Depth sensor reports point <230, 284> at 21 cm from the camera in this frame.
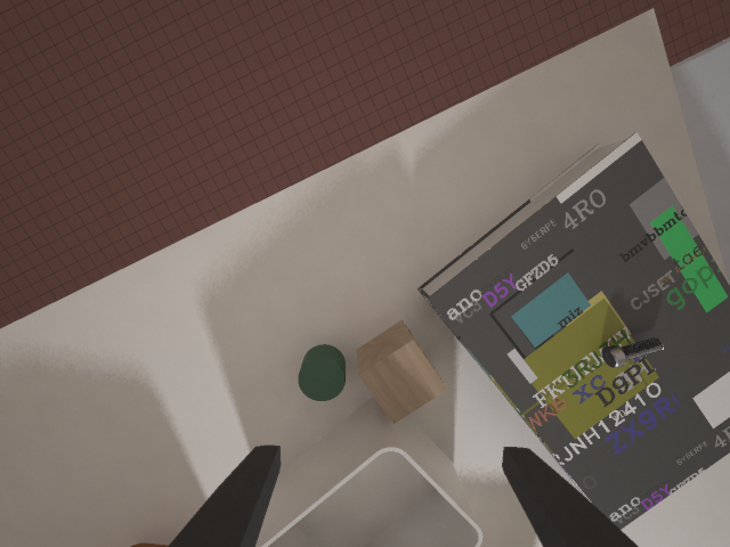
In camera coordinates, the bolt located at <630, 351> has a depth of 19.2 cm.
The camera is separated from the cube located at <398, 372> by 18.6 cm.
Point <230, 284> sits 21 cm from the camera.
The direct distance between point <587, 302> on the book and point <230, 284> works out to 21.9 cm.
